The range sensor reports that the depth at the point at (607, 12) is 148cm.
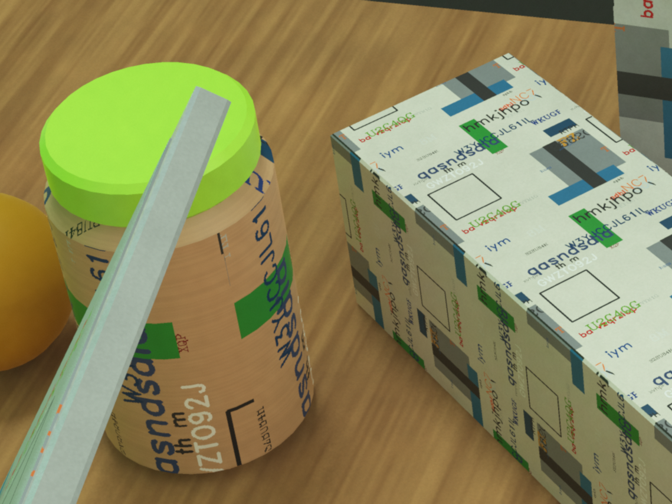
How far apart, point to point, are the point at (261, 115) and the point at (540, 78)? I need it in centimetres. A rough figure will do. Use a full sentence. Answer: The straight-line distance between the point at (261, 115) and the point at (540, 78) is 18cm.
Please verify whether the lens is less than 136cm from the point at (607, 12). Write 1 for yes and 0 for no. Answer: 0
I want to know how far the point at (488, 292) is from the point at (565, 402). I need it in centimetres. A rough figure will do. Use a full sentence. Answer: Measured point to point, the point at (488, 292) and the point at (565, 402) are 5cm apart.
